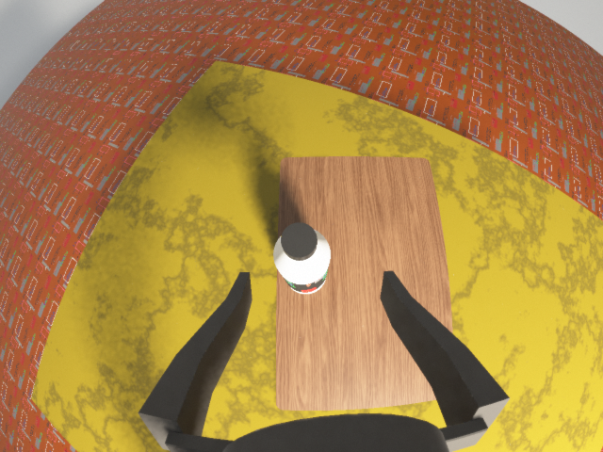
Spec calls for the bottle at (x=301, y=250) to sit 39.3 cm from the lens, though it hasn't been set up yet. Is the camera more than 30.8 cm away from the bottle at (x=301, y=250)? Nope
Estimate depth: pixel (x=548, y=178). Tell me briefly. 132.8 cm from the camera.
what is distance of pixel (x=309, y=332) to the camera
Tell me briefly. It's roughly 35.5 cm from the lens.
